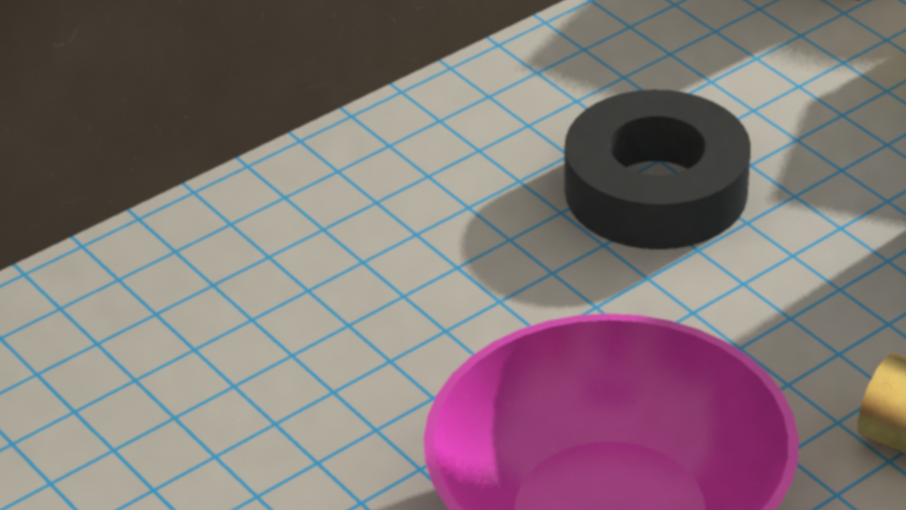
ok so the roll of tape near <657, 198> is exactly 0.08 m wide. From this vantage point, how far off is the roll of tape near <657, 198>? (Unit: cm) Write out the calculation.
Actual span = 8.0 cm, as given
Edges: (565, 169), (748, 169)
Span in pixels = 748 - 565 = 183 px
Focal length ~ 2390 px
Distance = focal length * actual span / span in pixels = 2390 * 8.0 / 183 = 104.5 cm
